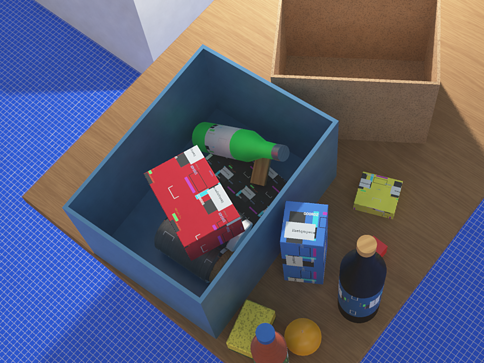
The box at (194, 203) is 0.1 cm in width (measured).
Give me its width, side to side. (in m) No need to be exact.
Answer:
It looks closer to 0.1 m, so I'd double-check that 0.1 cm.
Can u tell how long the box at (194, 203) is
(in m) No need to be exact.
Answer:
around 0.2 m
